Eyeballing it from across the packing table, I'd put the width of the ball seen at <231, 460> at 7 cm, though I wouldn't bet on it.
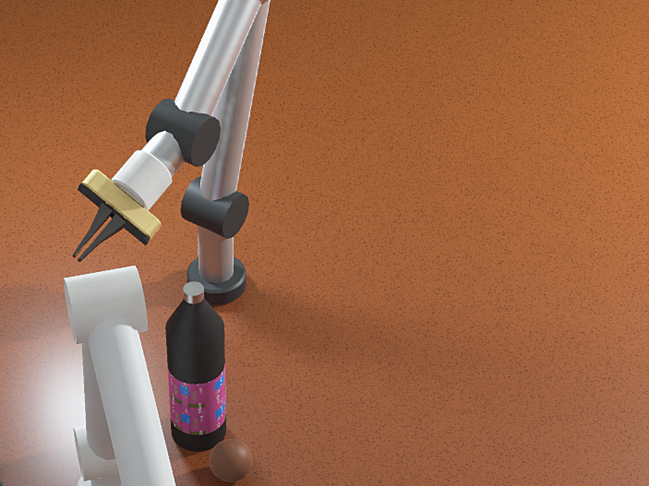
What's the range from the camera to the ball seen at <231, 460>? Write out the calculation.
Physical size ≈ 6.3 cm
Endpoints: (210, 460), (251, 460)
Size in pixels = 251 - 210 = 41 px
Focal length ≈ 1620 px
Depth = focal length · physical size / size in pixels = 1620 · 6.3 / 41 = 248.9 cm
